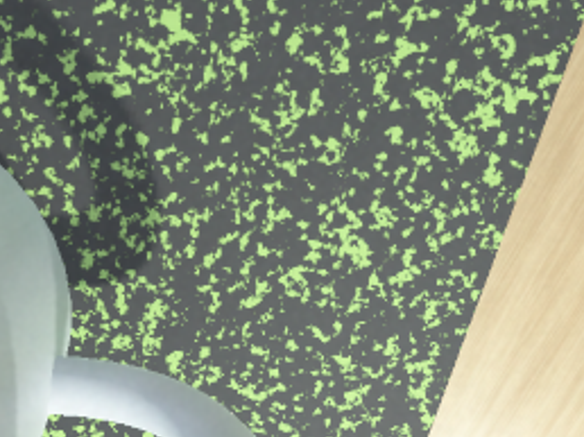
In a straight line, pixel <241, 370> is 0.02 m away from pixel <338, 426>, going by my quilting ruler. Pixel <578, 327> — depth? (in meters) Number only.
0.153
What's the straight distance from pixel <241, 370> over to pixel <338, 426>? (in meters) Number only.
0.02
